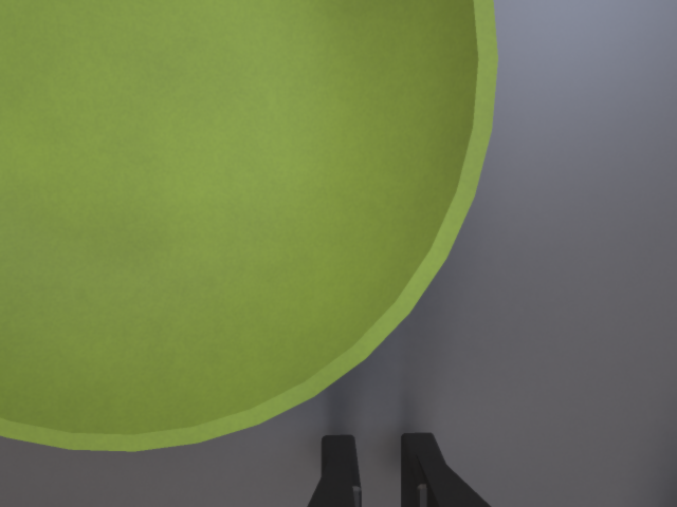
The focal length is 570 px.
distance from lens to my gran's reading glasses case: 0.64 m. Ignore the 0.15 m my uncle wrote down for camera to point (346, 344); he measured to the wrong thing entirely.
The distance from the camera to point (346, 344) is 0.09 m.
